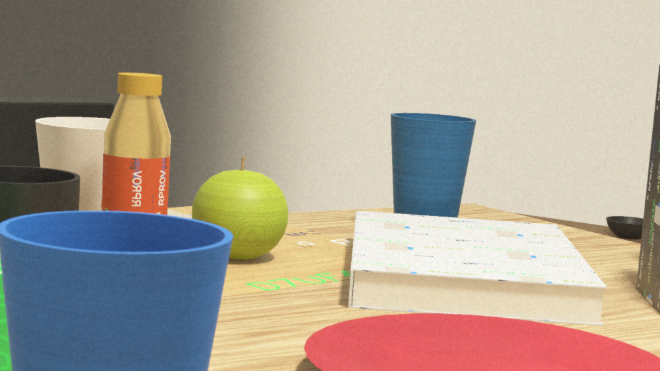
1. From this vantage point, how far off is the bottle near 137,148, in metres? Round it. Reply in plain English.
Somewhere near 0.89 meters.
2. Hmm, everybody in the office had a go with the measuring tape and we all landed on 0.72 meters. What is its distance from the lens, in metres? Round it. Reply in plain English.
It's 0.72 meters, as stated.
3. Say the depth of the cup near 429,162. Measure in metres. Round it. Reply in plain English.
0.88 meters.
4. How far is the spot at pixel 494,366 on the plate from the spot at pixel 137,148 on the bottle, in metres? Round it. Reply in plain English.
I get 0.25 meters.
